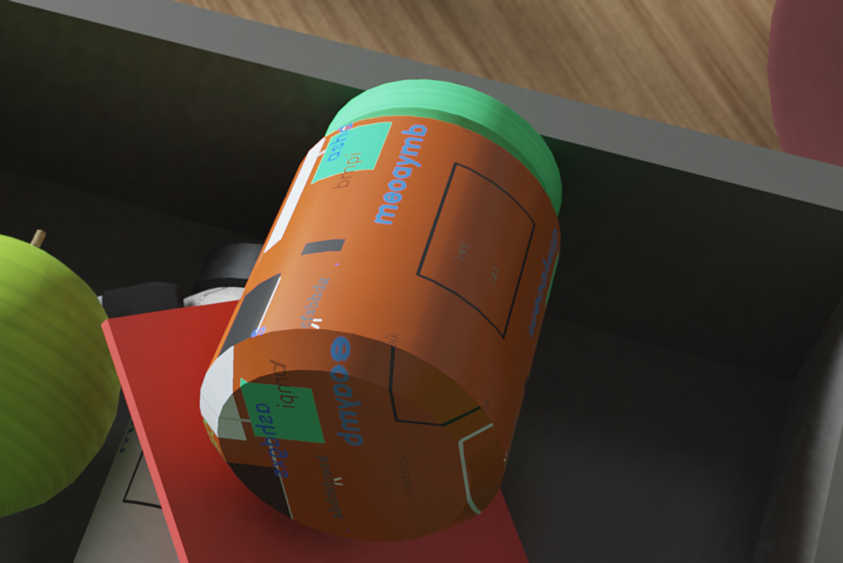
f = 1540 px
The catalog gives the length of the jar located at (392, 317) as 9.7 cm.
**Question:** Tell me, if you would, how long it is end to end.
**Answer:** The answer is 9.7 cm.

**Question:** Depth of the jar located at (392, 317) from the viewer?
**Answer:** 27.6 cm.

